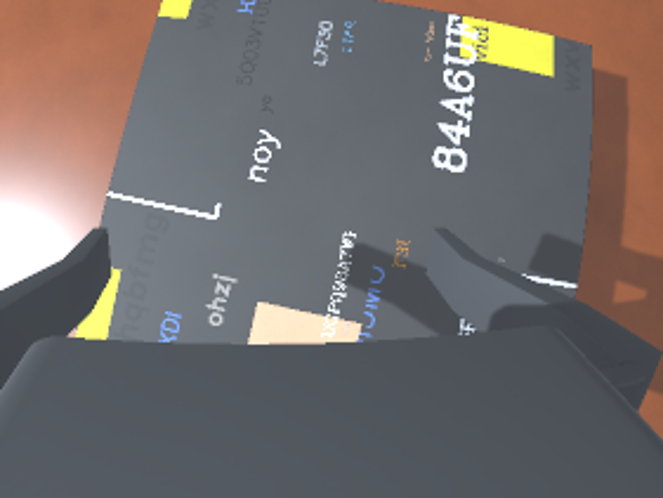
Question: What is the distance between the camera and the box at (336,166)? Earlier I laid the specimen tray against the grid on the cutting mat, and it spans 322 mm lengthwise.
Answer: around 226 mm

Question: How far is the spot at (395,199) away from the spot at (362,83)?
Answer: around 57 mm

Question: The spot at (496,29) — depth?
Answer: around 227 mm

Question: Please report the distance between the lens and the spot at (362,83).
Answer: around 227 mm

